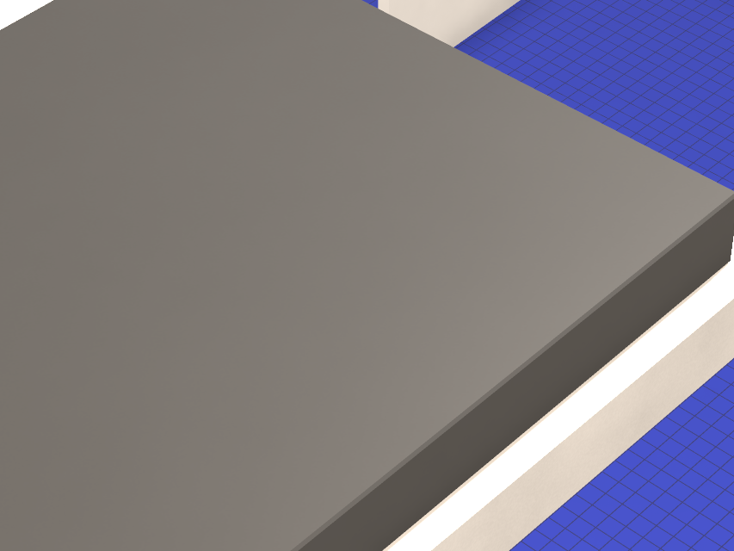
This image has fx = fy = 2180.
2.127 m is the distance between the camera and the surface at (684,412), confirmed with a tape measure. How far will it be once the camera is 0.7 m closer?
1.427 m

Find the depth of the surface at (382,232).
approx. 0.675 m

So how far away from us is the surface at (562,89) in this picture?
approx. 2.523 m

